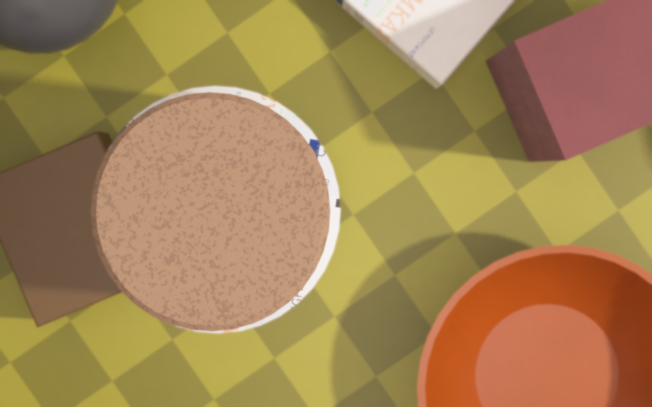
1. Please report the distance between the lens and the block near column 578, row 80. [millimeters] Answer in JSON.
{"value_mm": 396}
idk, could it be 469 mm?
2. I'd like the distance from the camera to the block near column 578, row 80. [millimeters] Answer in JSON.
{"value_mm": 396}
